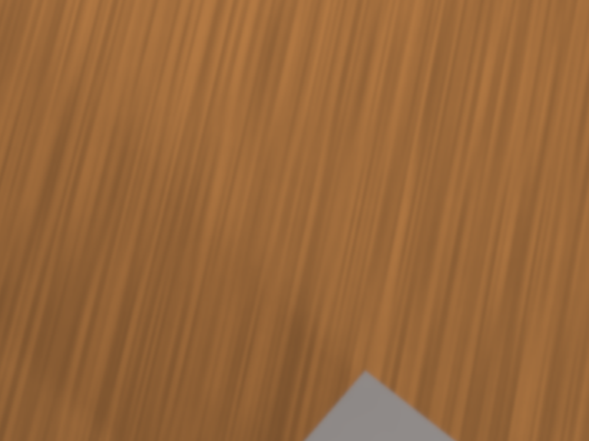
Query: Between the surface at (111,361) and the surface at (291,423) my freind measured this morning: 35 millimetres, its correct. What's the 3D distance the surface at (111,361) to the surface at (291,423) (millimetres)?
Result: 35
